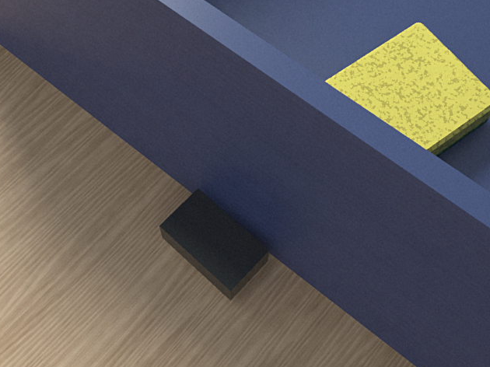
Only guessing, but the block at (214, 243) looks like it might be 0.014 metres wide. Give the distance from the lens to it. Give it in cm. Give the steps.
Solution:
True size: about 3.2 cm
Endpoints: (192, 266), (234, 220)
Size in pixels = sqrt((234 - 192)^2 + (266 - 220)^2) = 62 px
Focal length: about 720 px
Depth = focal length * true size / size in pixels = 720 * 3.2 / 62 = 37.2 cm
